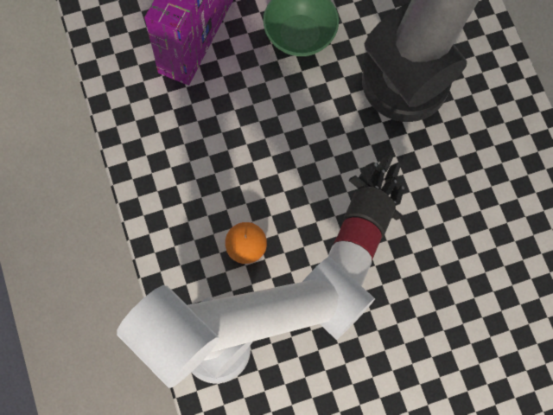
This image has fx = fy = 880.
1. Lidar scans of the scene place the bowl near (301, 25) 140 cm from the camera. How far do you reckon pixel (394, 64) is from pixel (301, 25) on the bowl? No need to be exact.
21 cm
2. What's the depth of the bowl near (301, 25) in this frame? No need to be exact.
140 cm
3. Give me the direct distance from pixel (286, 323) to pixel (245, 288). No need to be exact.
26 cm
